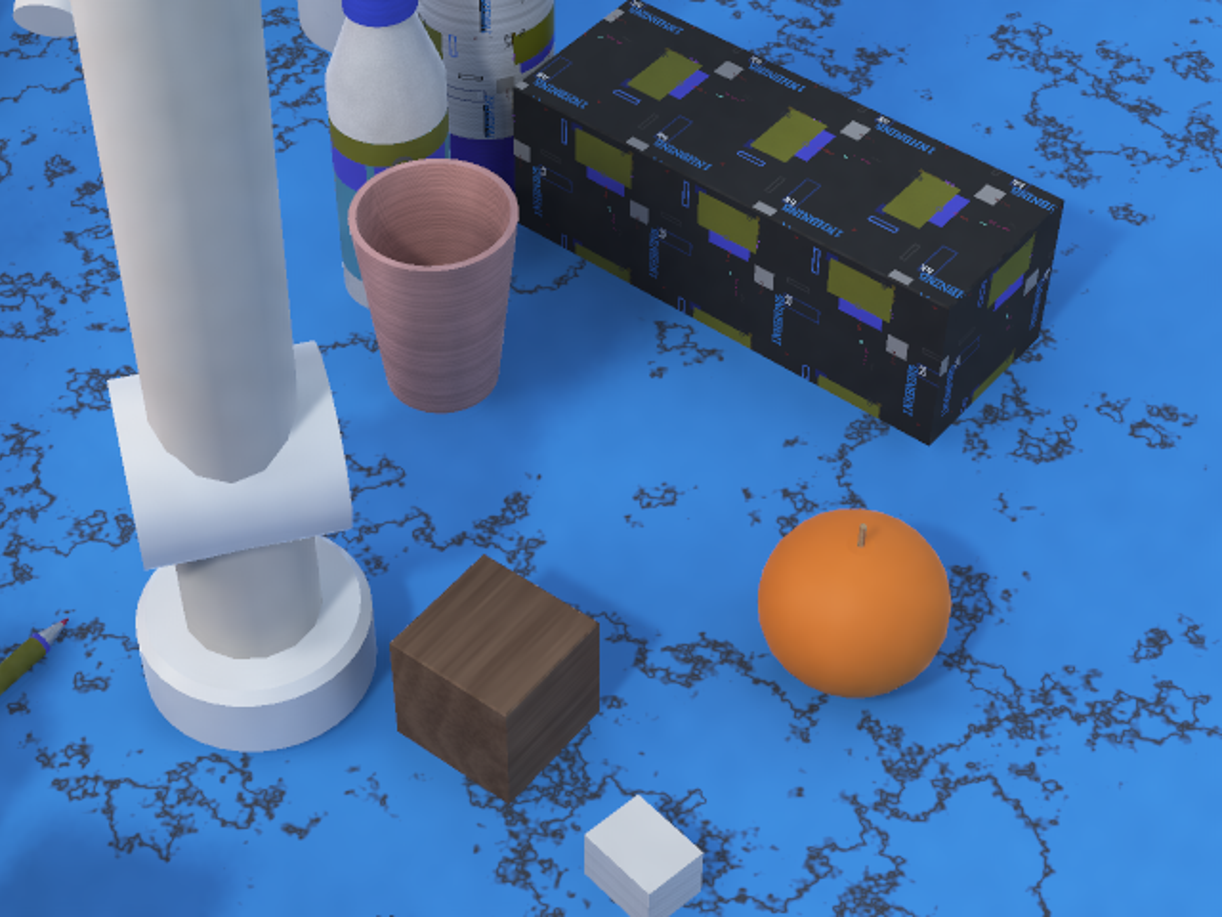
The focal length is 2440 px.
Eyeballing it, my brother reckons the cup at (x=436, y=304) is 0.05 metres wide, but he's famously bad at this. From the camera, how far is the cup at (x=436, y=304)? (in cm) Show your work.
Actual size ≈ 5.8 cm
Endpoints: (369, 302), (510, 267)
Size in pixels = √((510 - 369)² + (302 - 267)²) = 145 px
Distance from the camera = focal length × actual size / size in pixels = 2440 × 5.8 / 145 = 97.6 cm
